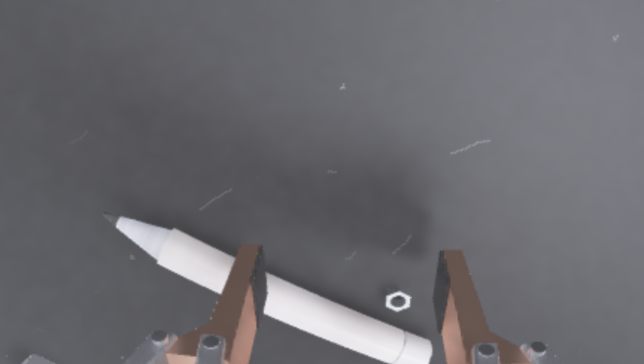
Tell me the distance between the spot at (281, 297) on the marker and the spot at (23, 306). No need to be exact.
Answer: 16 cm.
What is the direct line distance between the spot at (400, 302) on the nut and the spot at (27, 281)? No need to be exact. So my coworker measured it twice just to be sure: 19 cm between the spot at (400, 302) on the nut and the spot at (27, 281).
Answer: 19 cm.
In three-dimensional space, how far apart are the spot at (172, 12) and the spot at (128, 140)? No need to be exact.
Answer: 5 cm.
